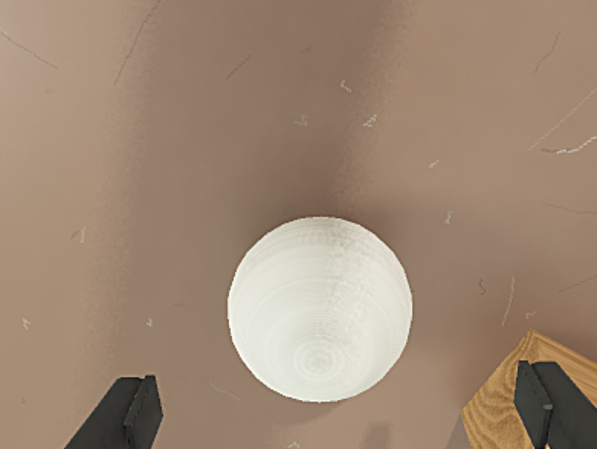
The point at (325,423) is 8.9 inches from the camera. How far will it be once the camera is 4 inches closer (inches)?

4.9 inches

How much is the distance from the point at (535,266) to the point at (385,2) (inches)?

4.1 inches

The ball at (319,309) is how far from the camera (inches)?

5.7 inches

